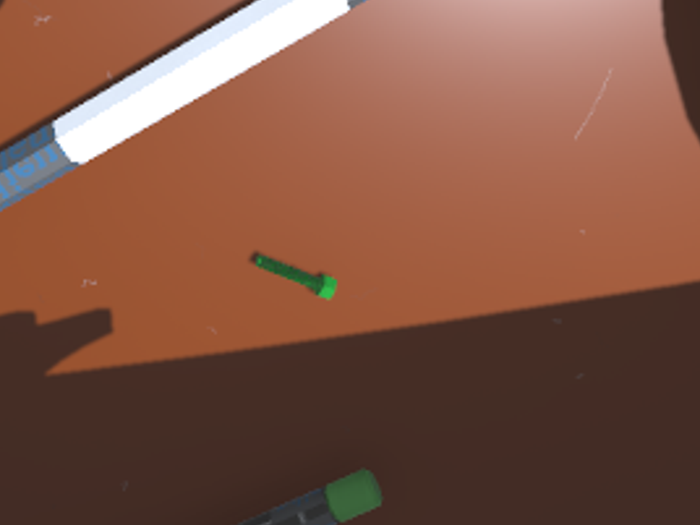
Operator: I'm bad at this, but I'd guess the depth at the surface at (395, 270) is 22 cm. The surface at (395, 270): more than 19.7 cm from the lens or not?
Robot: no
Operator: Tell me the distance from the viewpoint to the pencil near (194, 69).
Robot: 13.1 cm
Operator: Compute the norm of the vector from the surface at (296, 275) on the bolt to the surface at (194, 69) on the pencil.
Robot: 5.2 cm
